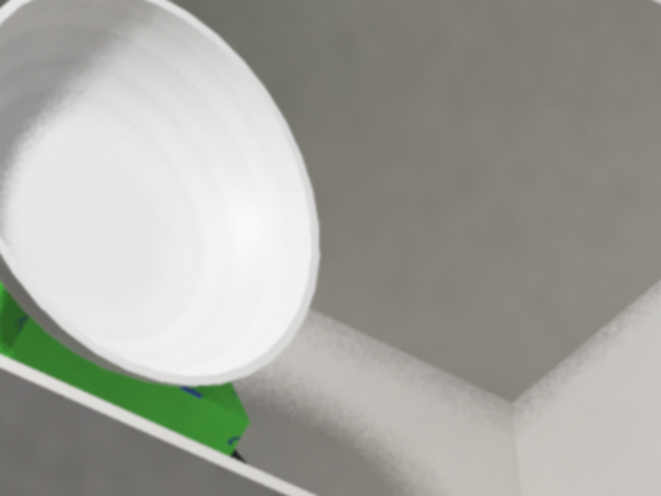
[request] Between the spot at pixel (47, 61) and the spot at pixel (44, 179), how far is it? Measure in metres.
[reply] ~0.03m
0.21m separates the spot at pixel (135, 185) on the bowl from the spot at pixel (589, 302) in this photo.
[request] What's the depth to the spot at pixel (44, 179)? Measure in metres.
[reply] ~1.6m
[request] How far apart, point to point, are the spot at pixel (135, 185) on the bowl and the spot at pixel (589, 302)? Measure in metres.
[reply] 0.21m
